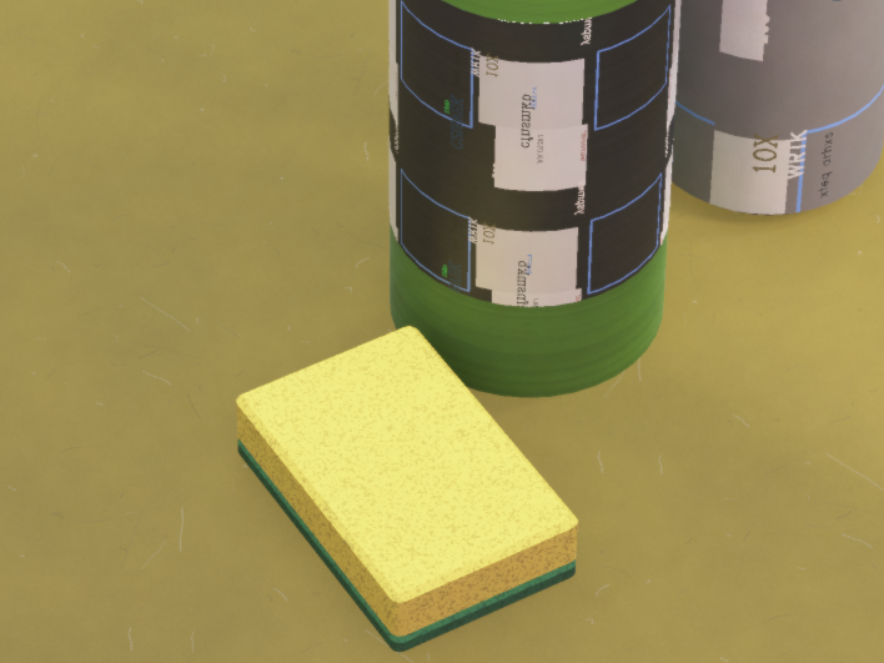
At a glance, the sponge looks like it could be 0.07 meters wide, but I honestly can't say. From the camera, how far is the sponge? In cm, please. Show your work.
Real span ≈ 6.8 cm
Edge pixels: (318, 554), (492, 418)
Span in the image = √((492 − 318)² + (554 − 418)²) = 221 px
Focal length ≈ 4610 px
Distance from the camera = focal length × real span / span in the image = 4610 × 6.8 / 221 = 141.8 cm
